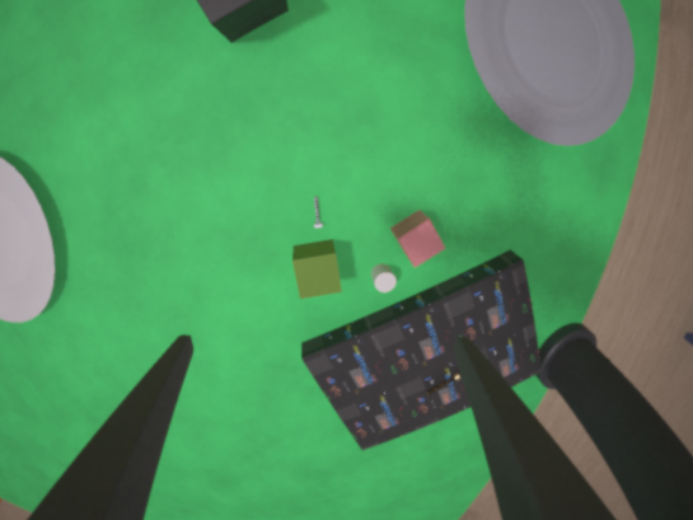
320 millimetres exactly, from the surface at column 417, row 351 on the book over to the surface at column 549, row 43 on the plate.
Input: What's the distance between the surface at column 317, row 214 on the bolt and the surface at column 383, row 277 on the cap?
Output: 79 millimetres.
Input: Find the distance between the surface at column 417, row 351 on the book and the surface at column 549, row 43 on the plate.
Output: 320 millimetres.
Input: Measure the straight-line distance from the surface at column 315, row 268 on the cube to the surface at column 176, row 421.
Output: 277 millimetres.
